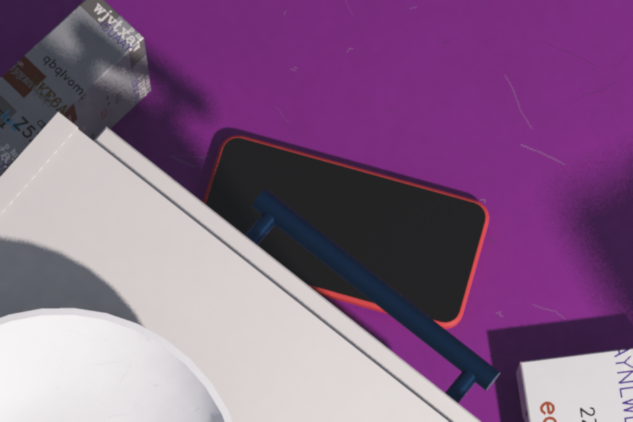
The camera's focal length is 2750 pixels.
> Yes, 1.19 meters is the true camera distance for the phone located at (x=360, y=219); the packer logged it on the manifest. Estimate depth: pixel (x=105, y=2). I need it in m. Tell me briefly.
The range from the camera to pixel (x=105, y=2) is 1.15 meters.
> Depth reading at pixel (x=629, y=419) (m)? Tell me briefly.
The camera is separated from pixel (x=629, y=419) by 1.15 meters.
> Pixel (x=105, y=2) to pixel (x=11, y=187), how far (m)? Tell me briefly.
Going straight from pixel (x=105, y=2) to pixel (x=11, y=187) covers 0.19 meters.
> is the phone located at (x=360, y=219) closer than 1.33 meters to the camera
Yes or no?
yes
